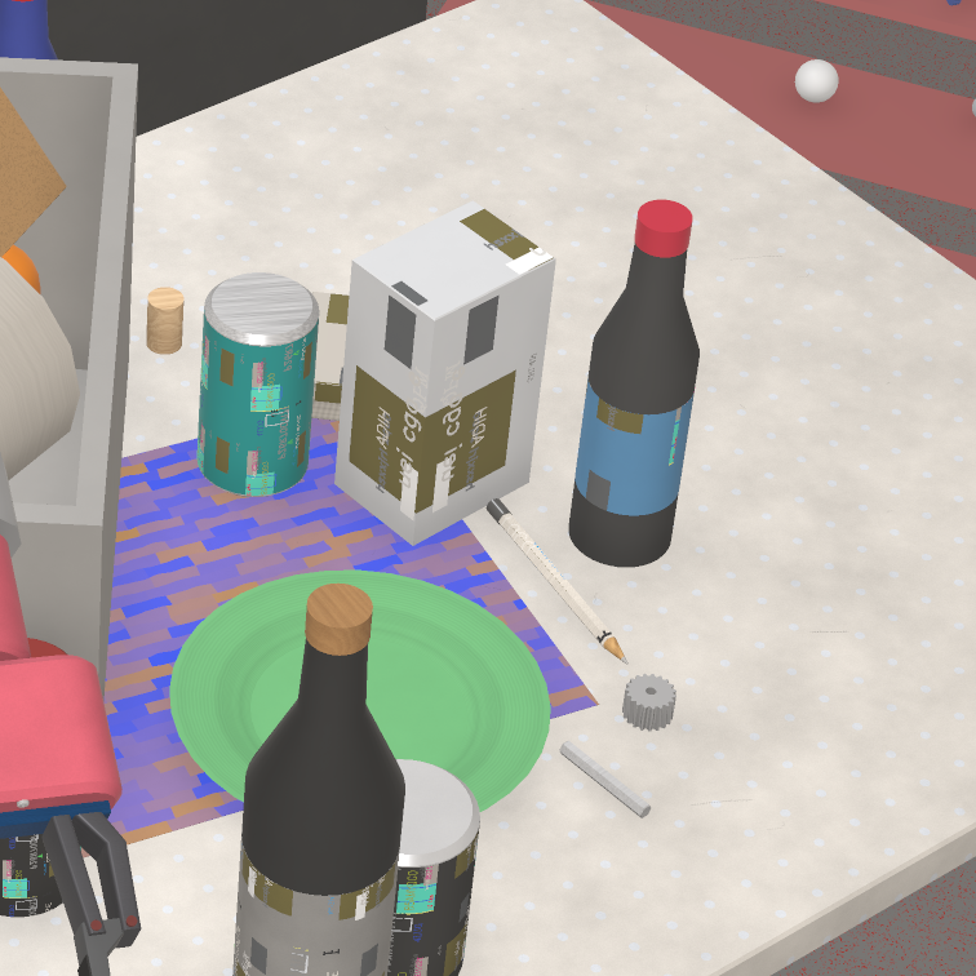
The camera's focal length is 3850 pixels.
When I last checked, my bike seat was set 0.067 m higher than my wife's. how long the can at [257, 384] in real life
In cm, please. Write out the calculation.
Depth: about 223.2 cm
Opposite edges: (252, 496), (263, 272)
Size in the image = sqrt((263 - 252)^2 + (496 - 272)^2) = 224 px
Physical size = depth * size in the image / focal length = 223.2 * 224 / 3850 = 13.0 cm
